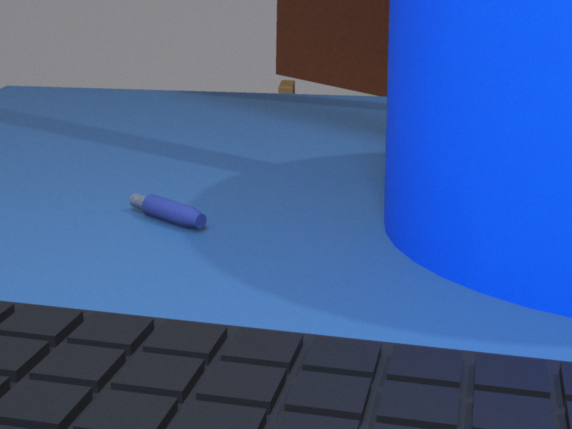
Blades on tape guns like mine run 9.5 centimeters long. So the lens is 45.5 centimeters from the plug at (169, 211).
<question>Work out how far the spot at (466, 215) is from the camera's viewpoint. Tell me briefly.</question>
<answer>The distance from the camera to the spot at (466, 215) is 37.8 centimeters.</answer>
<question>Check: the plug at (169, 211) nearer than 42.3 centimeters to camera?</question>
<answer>No.</answer>
